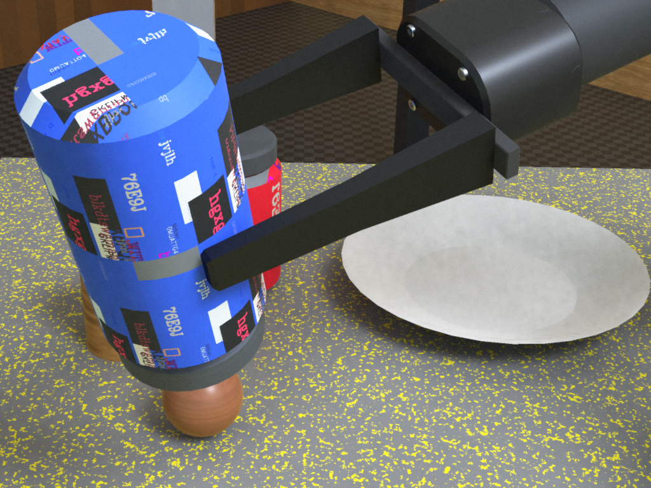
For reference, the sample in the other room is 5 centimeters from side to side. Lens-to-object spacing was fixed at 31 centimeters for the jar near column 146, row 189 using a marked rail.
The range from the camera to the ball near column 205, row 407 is 52 centimeters.
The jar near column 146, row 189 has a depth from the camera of 31 centimeters.
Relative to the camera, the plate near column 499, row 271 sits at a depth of 71 centimeters.
